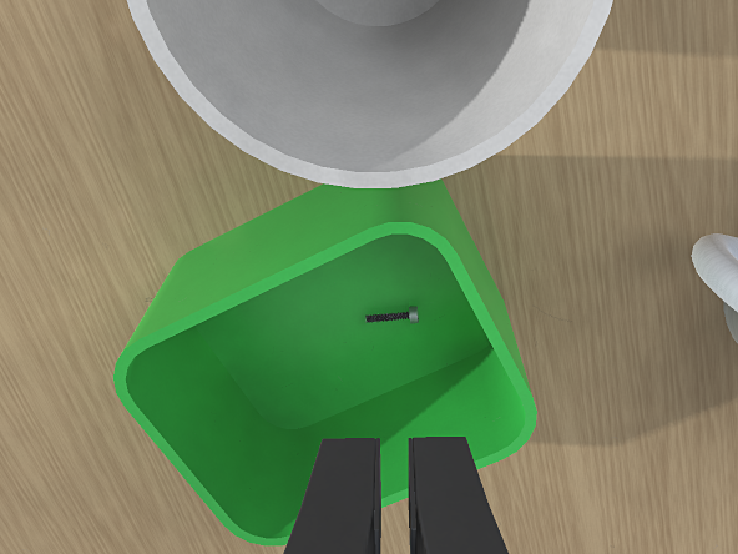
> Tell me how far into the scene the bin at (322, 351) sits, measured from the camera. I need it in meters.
around 0.255 metres
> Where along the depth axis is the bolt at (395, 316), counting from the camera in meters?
around 0.244 metres
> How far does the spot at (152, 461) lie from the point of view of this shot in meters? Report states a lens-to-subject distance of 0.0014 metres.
It looks closer to 0.282 metres, so I'd double-check that 0.0014 metres.
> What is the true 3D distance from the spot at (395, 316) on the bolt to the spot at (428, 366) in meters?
around 0.025 metres
